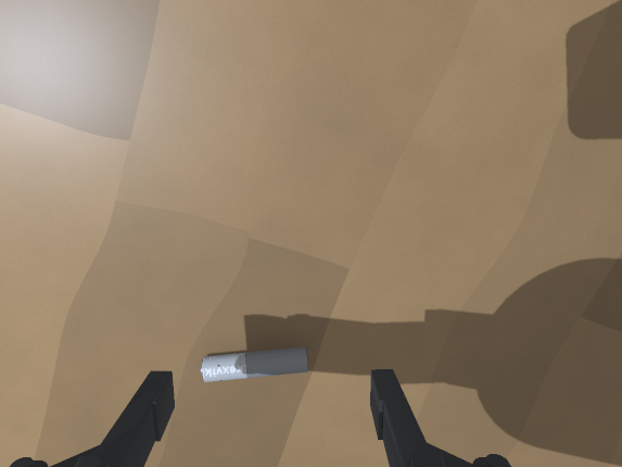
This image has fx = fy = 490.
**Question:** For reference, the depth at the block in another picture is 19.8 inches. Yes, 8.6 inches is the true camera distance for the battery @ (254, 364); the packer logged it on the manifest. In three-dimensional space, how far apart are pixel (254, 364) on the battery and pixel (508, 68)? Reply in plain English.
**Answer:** 6.5 inches

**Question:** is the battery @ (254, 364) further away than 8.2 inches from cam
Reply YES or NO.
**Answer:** YES

